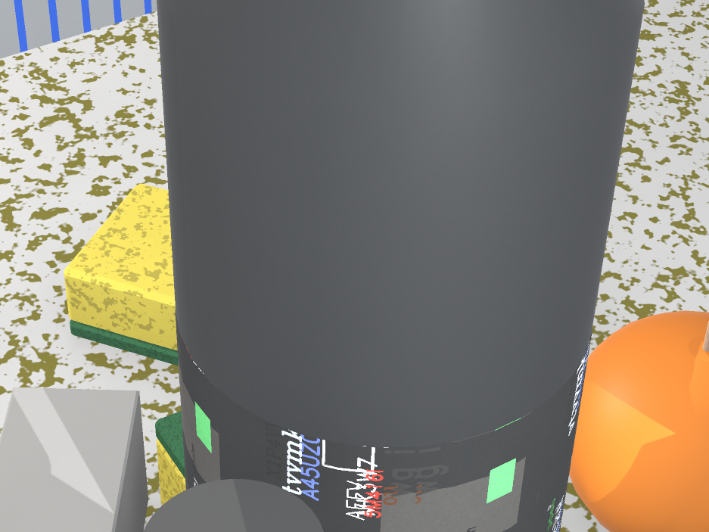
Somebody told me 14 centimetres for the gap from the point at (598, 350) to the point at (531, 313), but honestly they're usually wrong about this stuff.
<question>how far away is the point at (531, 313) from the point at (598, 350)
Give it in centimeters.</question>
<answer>18.5</answer>
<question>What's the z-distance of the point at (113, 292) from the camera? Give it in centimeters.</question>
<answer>53.4</answer>
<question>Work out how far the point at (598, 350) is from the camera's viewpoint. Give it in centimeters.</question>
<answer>47.3</answer>
